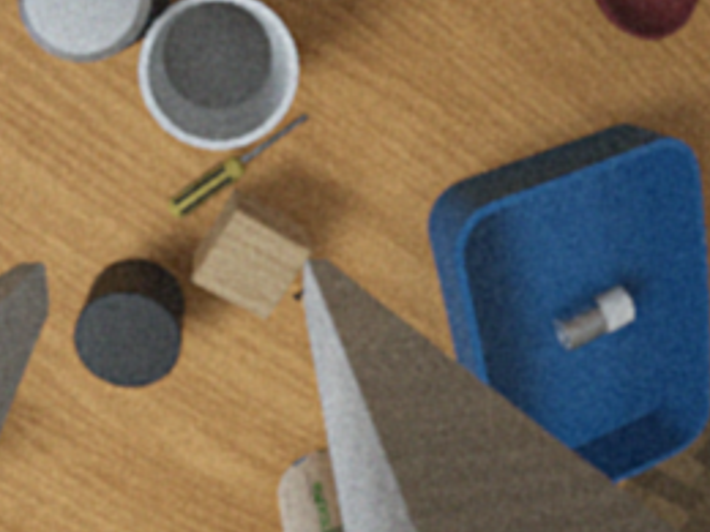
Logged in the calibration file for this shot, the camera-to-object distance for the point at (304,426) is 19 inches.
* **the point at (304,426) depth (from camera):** 19 inches
